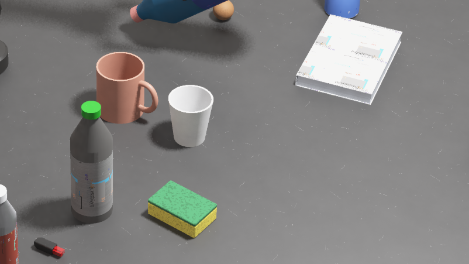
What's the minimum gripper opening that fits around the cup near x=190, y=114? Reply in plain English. Approximately 0.2 ft.
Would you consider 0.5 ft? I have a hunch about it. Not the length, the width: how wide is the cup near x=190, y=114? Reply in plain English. 0.2 ft wide.
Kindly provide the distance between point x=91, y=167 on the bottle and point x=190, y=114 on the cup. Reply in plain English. My estimate is 0.8 ft.
